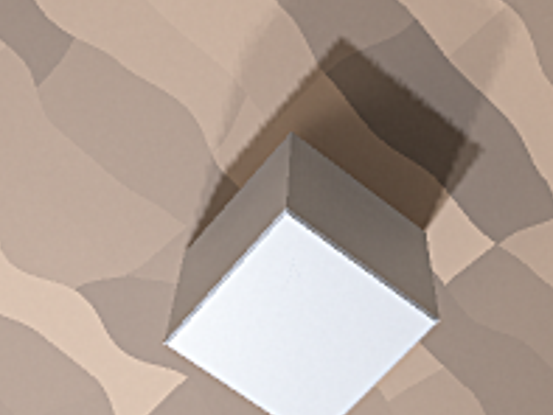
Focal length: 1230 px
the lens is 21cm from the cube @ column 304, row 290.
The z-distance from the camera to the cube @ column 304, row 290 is 21cm.
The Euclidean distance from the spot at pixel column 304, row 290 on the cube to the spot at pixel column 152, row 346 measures 5.7cm.
